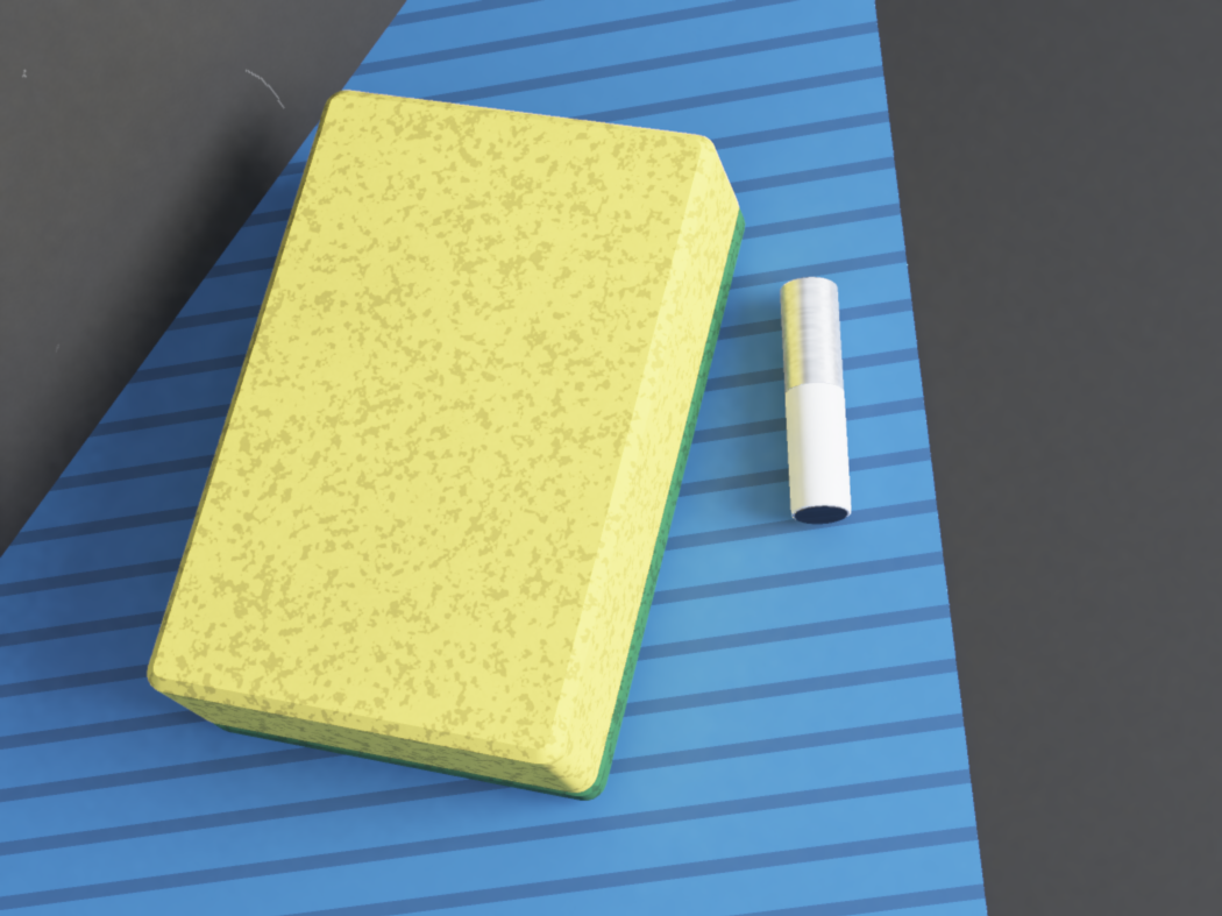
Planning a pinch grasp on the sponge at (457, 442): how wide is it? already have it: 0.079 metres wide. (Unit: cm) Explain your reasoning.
Real size ≈ 7.9 cm (from the question)
Answer: 7.9 cm
